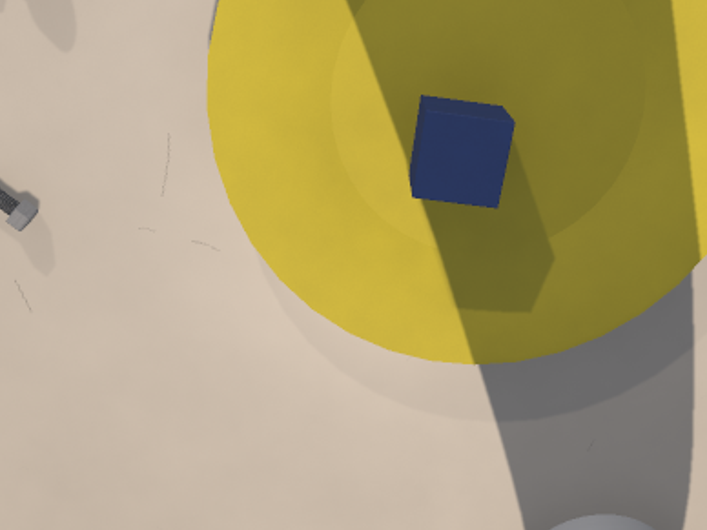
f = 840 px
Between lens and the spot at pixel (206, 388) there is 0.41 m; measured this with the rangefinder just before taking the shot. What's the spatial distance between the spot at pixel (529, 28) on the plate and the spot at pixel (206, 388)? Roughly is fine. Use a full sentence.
Measured point to point, the spot at pixel (529, 28) on the plate and the spot at pixel (206, 388) are 0.22 m apart.
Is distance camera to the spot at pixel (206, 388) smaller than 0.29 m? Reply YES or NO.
NO
